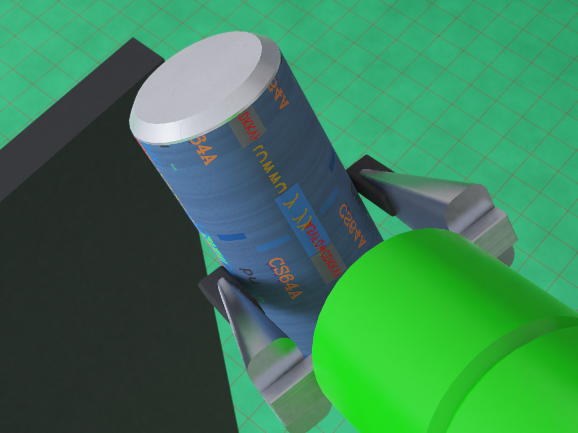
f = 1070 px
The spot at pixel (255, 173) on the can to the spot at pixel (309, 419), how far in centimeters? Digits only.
7.6
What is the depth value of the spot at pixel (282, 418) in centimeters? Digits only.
30.7
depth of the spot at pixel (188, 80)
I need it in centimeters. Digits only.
33.2
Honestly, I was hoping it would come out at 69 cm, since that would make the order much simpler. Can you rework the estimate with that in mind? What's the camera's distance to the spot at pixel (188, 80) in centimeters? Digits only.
33.2
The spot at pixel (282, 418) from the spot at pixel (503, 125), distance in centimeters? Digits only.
127.3
